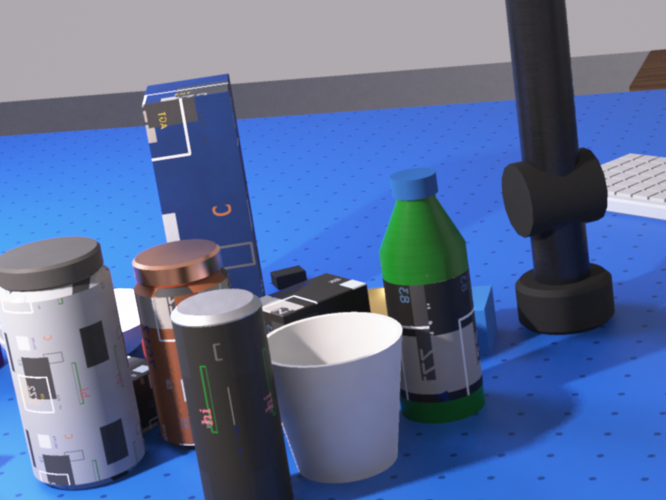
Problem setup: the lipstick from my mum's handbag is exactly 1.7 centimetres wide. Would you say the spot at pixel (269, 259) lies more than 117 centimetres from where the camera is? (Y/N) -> Y
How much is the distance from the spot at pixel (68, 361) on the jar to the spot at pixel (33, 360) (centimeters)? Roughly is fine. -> ~2 centimetres
